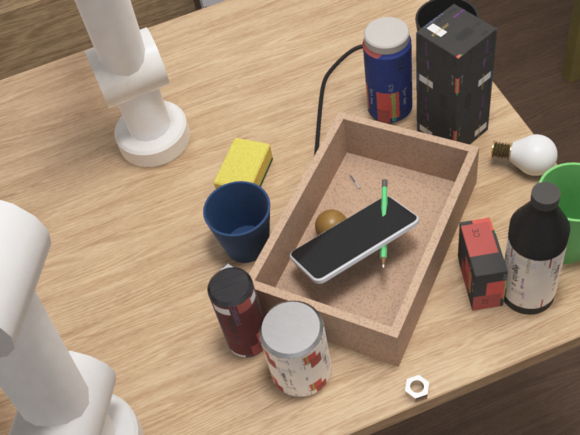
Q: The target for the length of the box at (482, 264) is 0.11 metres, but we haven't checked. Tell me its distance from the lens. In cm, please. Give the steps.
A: Physical size ≈ 11.2 cm
Opposite edges: (470, 220), (494, 306)
Size in pixels = sqrt((494 - 470)^2 + (306 - 220)^2) = 89 px
Focal length ≈ 860 px
Depth = focal length * physical size / size in pixels = 860 * 11.2 / 89 = 108.2 cm
